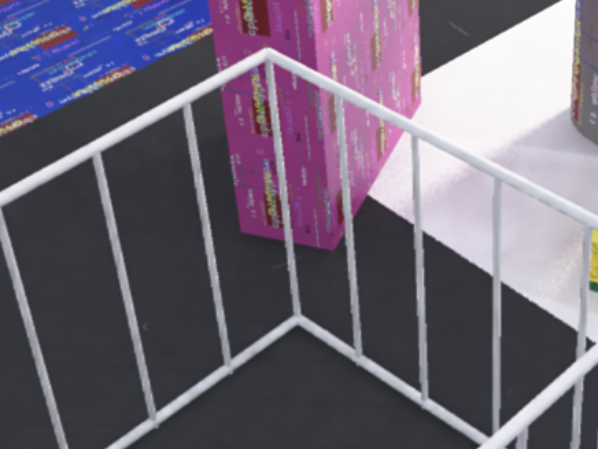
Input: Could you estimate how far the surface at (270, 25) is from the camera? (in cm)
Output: About 69.9 cm from the camera.
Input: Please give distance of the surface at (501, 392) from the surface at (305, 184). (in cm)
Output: I get 16.3 cm.
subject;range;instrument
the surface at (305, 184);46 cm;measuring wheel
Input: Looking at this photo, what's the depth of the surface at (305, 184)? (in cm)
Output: It's 46 cm away.
